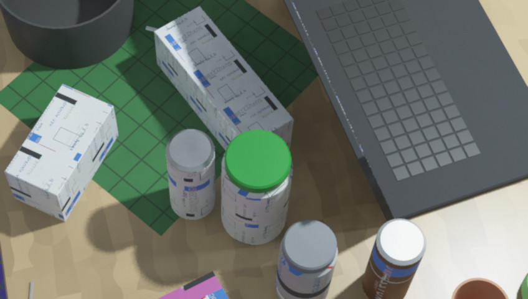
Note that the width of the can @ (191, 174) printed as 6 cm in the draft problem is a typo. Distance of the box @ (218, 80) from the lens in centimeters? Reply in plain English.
It's about 127.2 cm away.
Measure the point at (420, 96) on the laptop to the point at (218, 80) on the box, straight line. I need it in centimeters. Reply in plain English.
The distance is about 26.1 cm.
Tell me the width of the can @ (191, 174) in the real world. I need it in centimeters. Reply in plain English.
That'd be about 5.1 cm.
